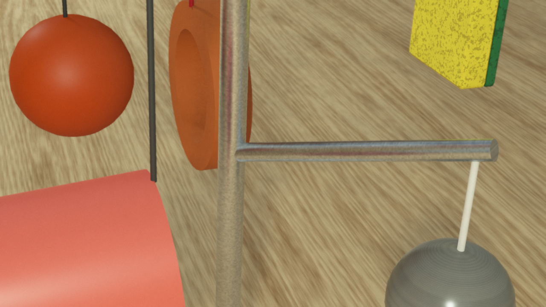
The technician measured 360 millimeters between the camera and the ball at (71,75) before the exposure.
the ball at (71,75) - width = 55 millimeters.
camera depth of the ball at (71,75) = 360 millimeters.
